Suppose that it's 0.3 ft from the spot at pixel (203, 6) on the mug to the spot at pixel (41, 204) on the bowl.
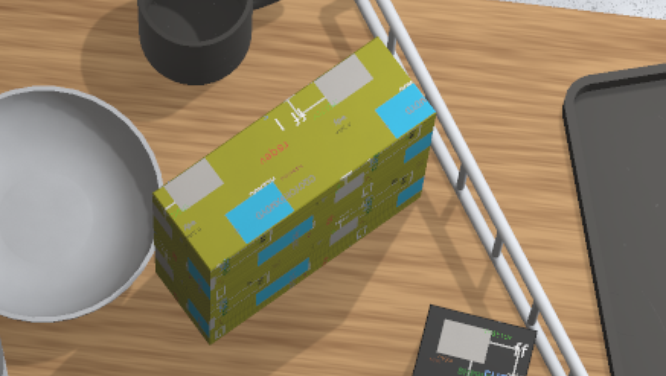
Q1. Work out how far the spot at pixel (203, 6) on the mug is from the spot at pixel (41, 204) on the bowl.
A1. It comes to 0.3 ft.

